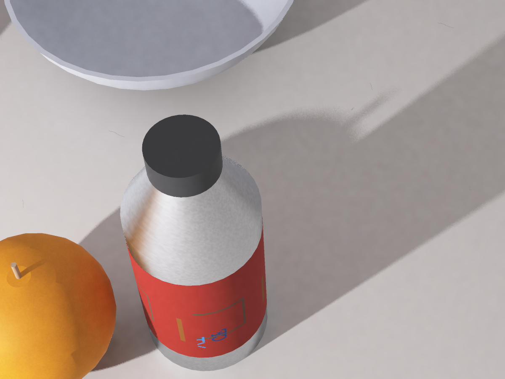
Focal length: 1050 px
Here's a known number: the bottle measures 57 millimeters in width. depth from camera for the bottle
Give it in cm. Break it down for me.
Actual span ~ 5.7 cm, as given
Opposite edges: (130, 259), (262, 226)
Span in the image = sqrt((262 - 130)**2 + (259 - 226)**2) = 136 px
Distance = focal length * actual span / span in the image = 1050 * 5.7 / 136 = 44.0 cm
